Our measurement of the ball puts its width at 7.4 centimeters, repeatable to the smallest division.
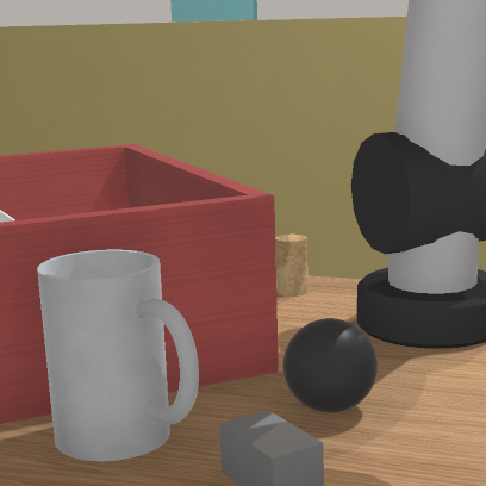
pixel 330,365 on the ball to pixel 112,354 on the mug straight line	17.1 centimeters
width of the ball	7.4 centimeters
